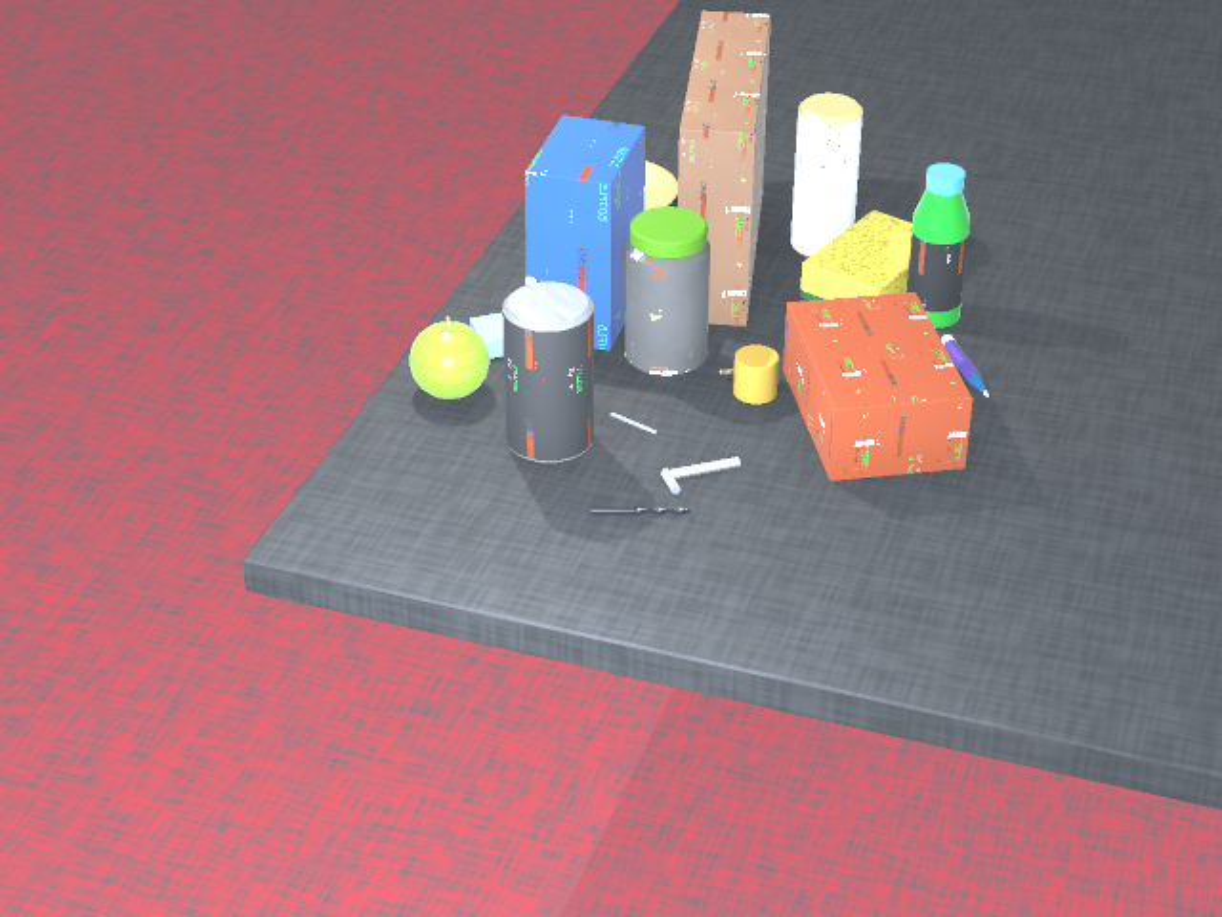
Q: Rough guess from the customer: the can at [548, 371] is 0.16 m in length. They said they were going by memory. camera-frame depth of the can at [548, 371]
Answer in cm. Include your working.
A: Physical span: about 13.3 cm
Edge pixels: (547, 283), (547, 463)
Span in pixels = 463 - 283 = 180 px
Focal length: about 2370 px
Depth = focal length * physical span / span in pixels = 2370 * 13.3 / 180 = 175.1 cm
